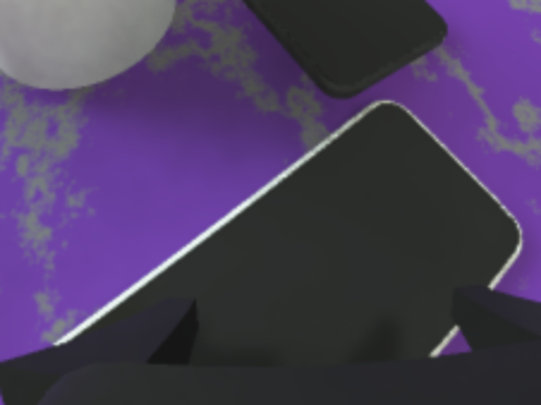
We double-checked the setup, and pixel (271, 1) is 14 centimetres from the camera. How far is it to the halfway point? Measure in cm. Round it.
7 centimetres
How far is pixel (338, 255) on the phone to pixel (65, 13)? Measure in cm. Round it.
about 9 centimetres
